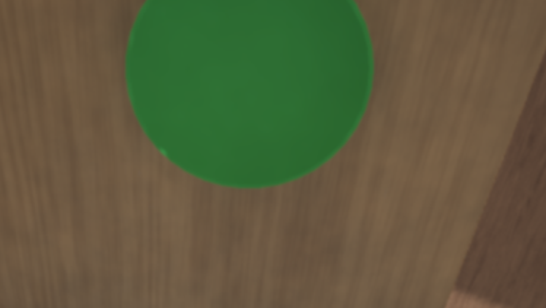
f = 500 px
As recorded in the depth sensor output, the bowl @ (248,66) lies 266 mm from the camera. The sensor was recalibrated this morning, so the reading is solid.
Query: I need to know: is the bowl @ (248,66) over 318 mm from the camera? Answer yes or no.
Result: no
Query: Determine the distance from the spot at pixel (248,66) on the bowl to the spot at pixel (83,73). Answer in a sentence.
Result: I get 91 mm.
